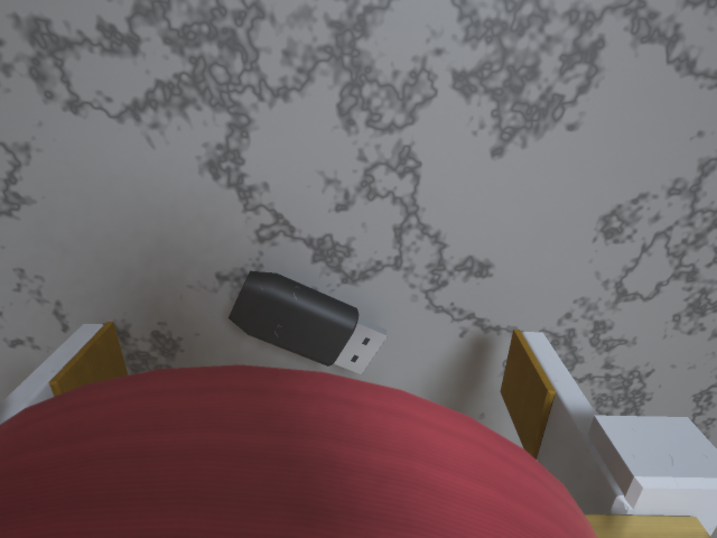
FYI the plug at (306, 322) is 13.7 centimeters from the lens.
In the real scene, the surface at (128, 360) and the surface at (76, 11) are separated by 11.1 centimeters, point to point.
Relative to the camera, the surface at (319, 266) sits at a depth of 14.2 centimeters.
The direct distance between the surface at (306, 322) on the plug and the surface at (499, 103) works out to 8.6 centimeters.
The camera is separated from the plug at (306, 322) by 13.7 centimeters.
